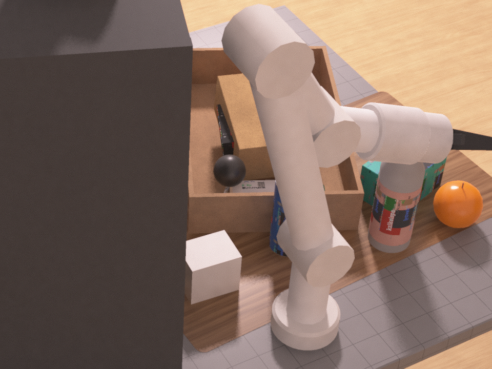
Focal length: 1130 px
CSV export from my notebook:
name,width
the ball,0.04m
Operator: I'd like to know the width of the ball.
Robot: 0.04m.
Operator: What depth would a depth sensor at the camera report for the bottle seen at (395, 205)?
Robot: 1.34m.
